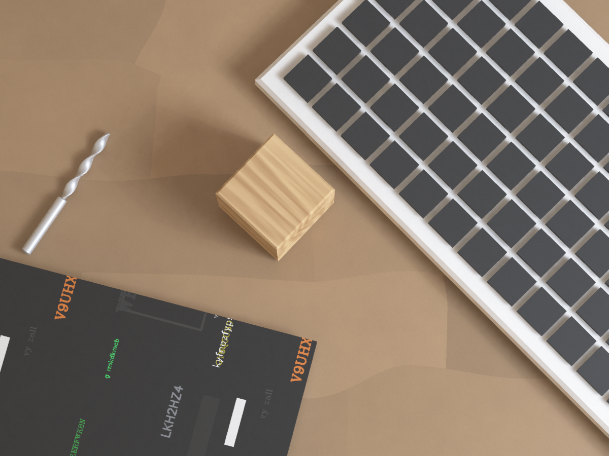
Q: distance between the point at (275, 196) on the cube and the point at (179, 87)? About 0.084 metres
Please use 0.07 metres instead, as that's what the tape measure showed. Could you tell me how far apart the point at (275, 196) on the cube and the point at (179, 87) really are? 0.07 metres
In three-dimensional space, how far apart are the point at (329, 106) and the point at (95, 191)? About 0.098 metres
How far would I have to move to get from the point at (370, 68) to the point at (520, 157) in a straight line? About 0.068 metres
